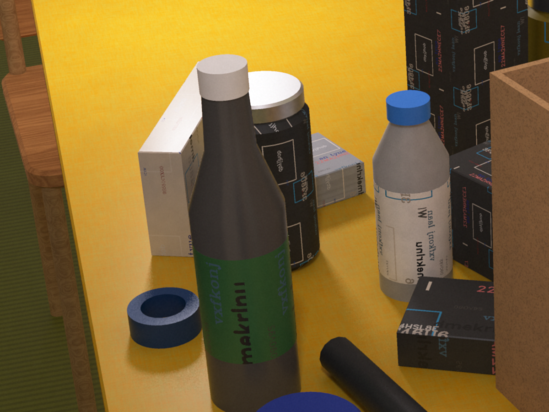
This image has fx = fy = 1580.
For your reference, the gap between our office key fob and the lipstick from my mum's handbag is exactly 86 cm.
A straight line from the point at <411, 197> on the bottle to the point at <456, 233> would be 9 cm long.
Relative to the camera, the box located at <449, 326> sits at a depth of 103 cm.
